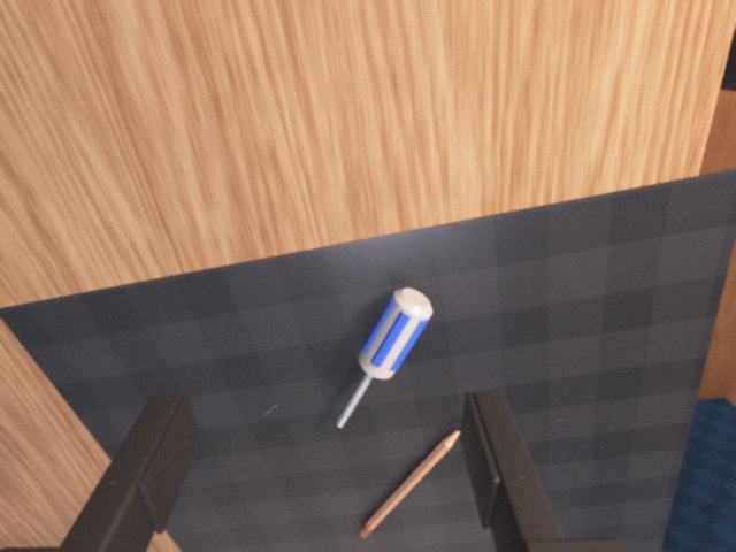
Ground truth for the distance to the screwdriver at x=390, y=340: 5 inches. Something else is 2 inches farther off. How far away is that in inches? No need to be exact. 7
